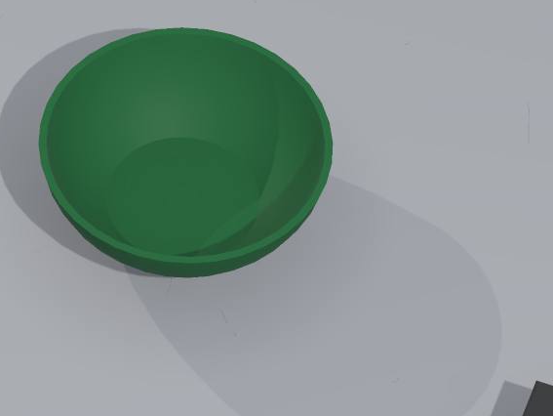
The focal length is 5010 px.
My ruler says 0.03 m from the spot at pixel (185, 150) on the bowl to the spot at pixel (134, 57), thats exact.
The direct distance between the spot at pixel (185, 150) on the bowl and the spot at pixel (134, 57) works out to 0.03 m.
